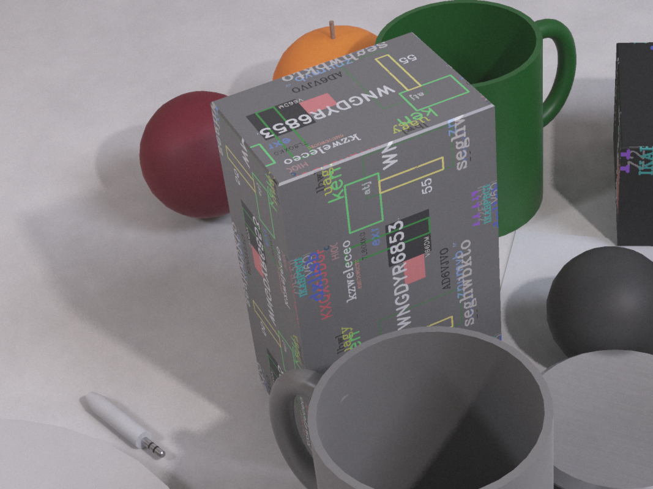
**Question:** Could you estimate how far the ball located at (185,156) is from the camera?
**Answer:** About 72.3 centimetres.

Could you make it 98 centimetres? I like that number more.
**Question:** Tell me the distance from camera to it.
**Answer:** 72.3 centimetres or so.

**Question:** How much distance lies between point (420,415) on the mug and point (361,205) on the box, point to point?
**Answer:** It's about 8.7 centimetres.

